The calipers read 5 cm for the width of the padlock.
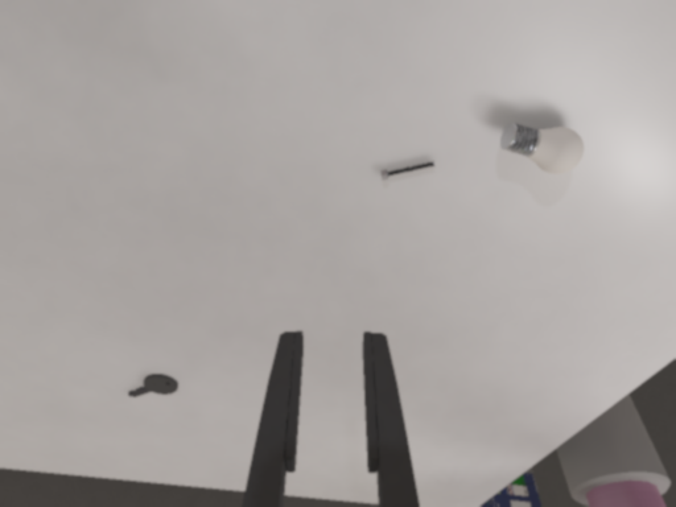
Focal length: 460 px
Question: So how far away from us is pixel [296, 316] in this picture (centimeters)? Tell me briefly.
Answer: The scene depth at pixel [296, 316] is 30.3 cm.

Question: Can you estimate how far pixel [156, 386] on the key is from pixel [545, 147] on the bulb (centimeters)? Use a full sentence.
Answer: A straight line from pixel [545, 147] on the bulb to pixel [156, 386] on the key would be 31.8 cm long.

